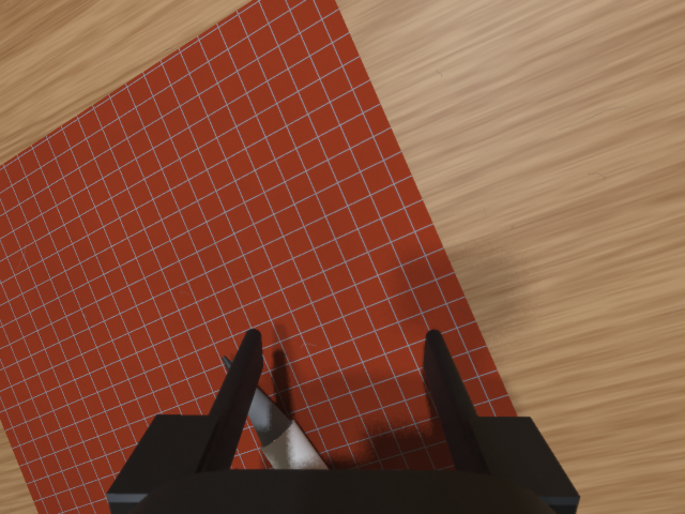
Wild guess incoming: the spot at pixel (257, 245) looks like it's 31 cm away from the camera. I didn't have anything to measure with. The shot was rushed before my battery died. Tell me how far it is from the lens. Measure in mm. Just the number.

181

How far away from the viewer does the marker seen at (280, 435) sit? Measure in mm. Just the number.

169

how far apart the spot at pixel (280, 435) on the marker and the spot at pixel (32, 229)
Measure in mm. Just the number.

168

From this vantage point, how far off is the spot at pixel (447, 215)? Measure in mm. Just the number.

163

